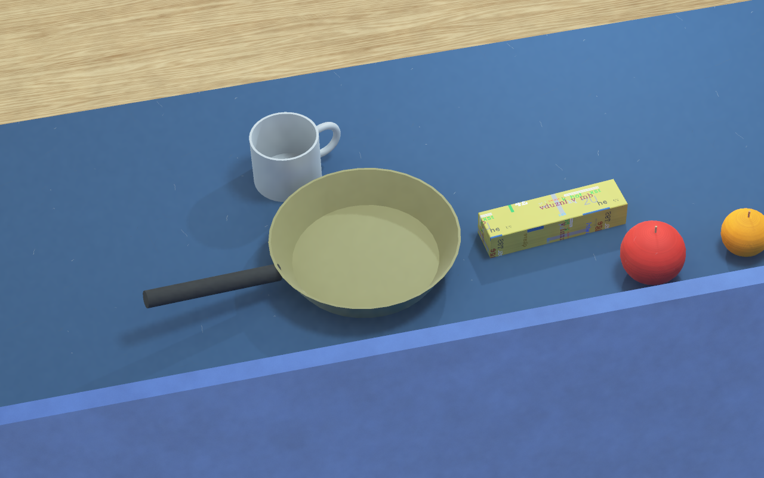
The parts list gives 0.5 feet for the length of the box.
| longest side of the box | 0.5 feet |
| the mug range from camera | 6.3 feet |
